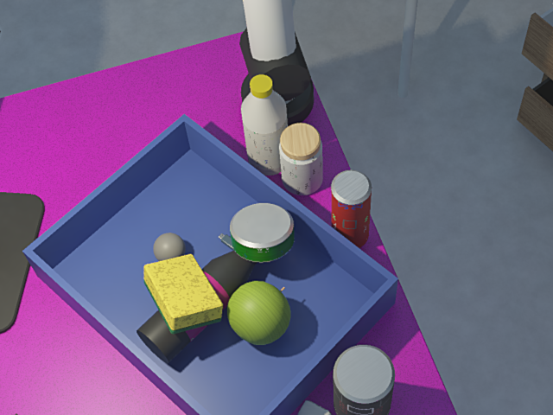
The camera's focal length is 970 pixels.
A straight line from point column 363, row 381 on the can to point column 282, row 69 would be 46.5 centimetres long.
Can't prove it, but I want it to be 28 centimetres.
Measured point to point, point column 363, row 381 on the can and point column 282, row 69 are 46.5 centimetres apart.
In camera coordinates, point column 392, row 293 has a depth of 128 centimetres.
